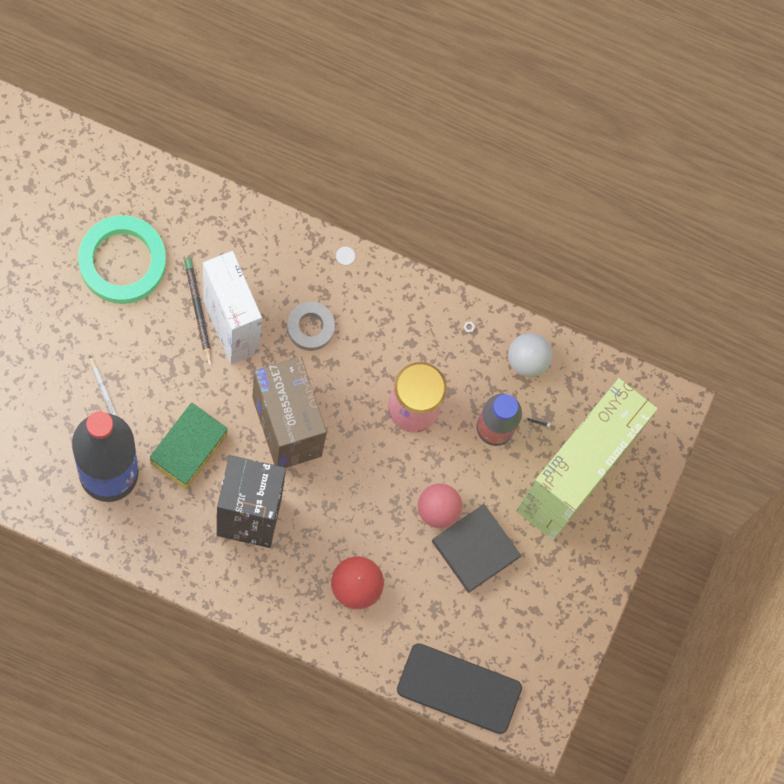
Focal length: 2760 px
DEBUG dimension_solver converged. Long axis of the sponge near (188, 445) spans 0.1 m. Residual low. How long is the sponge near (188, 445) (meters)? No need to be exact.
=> 0.1 m
